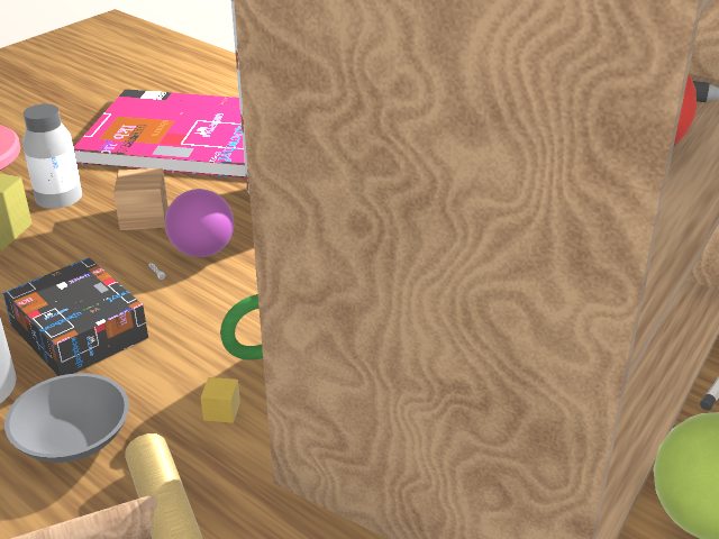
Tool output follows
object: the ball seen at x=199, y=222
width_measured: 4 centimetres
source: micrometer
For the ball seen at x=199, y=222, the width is 4 centimetres.
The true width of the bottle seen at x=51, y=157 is 3 centimetres.
